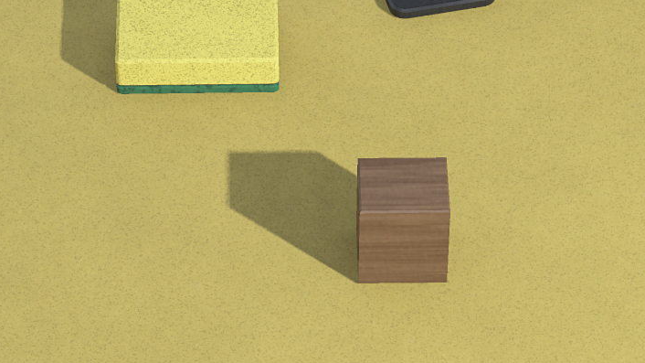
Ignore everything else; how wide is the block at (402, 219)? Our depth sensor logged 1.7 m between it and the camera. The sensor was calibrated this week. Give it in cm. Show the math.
Depth = 170.0 cm (your figure)
Edges: (356, 220), (449, 220)
Size in the image = 449 - 356 = 93 px
Focal length ≈ 2990 px
Physical size = depth * size in the image / focal length = 170.0 * 93 / 2990 = 5.3 cm
